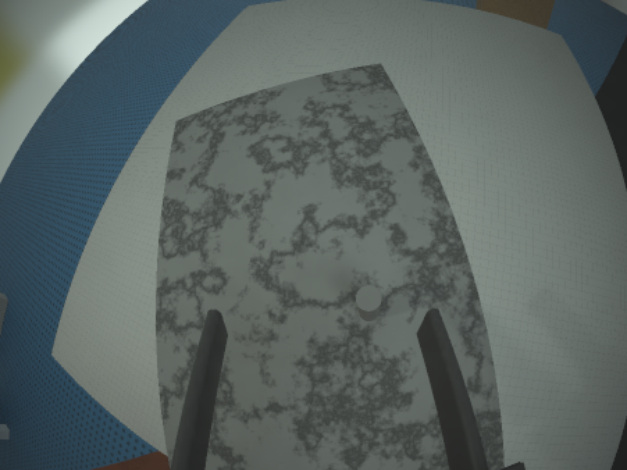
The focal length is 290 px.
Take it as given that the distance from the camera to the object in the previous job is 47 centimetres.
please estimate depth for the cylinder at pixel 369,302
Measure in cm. around 19.1 centimetres
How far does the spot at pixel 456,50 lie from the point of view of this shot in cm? around 37.3 centimetres
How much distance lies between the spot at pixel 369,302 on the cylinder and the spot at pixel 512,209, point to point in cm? around 20.1 centimetres
